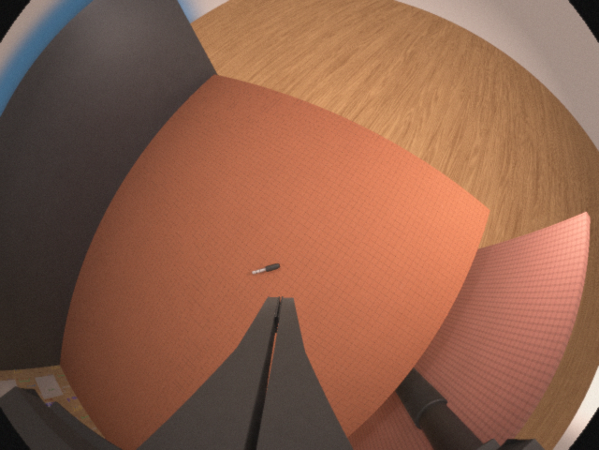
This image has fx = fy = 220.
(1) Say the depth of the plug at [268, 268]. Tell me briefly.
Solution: Maybe 41.8cm.
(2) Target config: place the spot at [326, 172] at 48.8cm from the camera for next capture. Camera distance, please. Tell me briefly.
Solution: Roughly 46.4cm.
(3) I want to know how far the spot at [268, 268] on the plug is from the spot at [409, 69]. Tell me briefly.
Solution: 226.3cm
